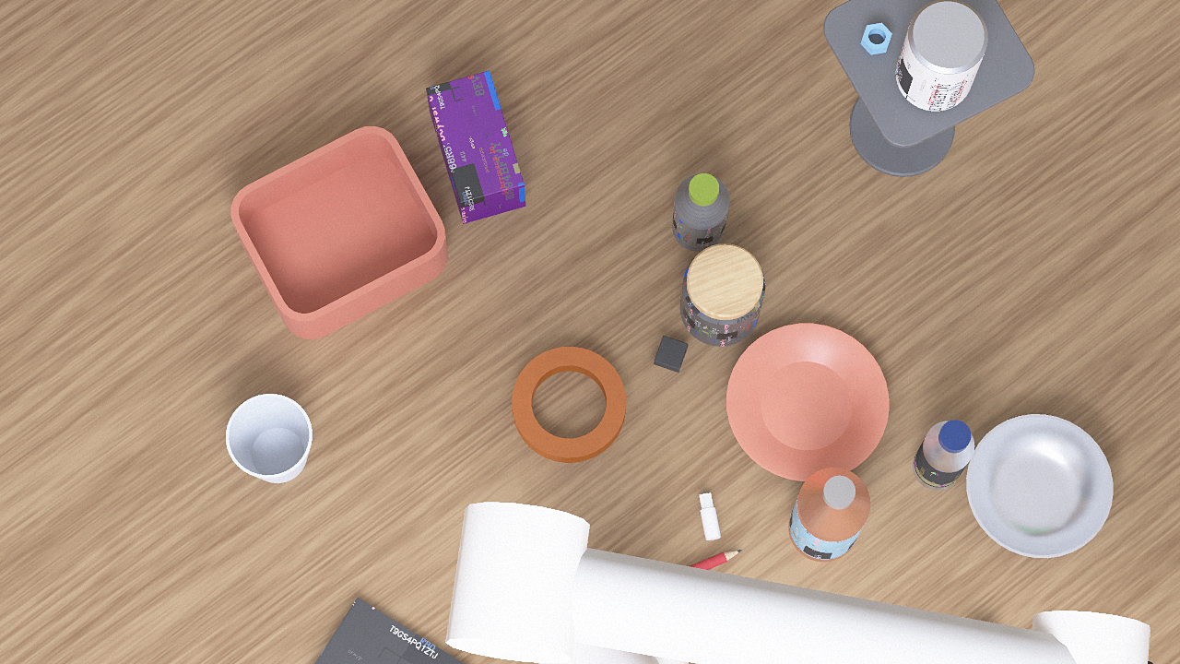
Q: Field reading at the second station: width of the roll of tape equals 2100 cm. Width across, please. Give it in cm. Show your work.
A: 2100 cm can't be right, so I'll go by the picture.
Depth ≈ 275.4 cm
Endpoints: (512, 404), (625, 404)
Size in pixels = 625 - 512 = 113 px
Focal length ≈ 2730 px
Actual size = depth · size in pixels / focal length = 275.4 · 113 / 2730 = 11.4 cm
